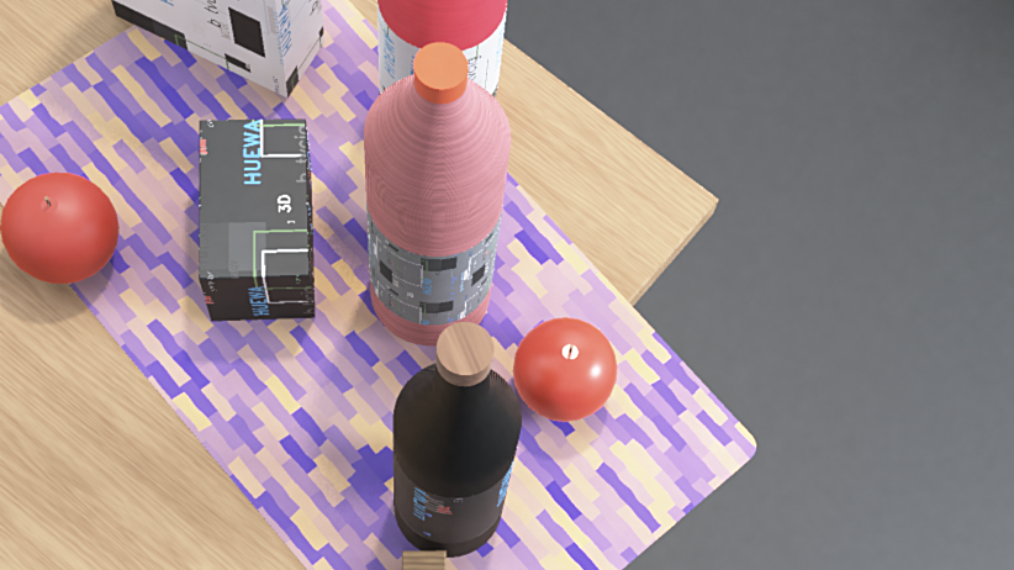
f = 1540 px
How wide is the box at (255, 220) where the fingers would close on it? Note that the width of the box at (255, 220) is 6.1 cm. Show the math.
Real span = 6.1 cm (as stated)
No estimate is needed, so the answer is 6.1 cm.
